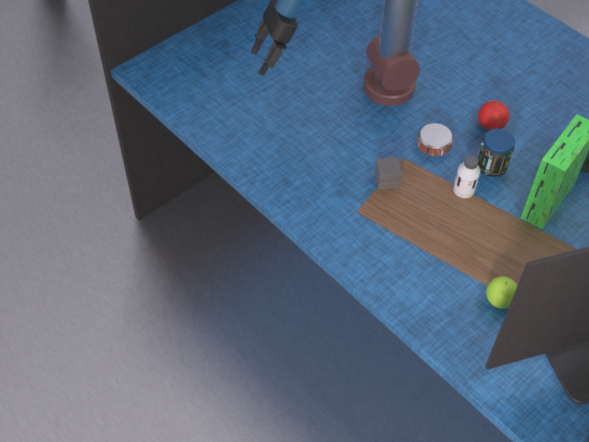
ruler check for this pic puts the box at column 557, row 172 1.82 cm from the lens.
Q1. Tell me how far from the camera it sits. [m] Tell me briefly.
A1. That 1.82 cm doesn't fit this picture. I'd estimate 1.82 m.

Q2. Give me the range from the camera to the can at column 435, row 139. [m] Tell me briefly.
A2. It's roughly 2.09 m from the lens.

